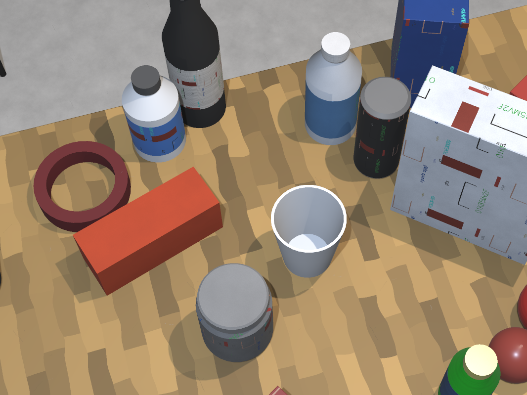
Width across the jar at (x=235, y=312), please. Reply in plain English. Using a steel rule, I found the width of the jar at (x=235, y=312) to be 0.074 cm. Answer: I think there's been a mix-up: it looks like 0.074 m, not 0.074 cm.
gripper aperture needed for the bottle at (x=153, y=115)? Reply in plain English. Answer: Around 0.059 m, I'd say.
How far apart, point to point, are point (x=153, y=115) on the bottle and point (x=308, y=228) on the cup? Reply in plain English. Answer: Around 0.207 m.
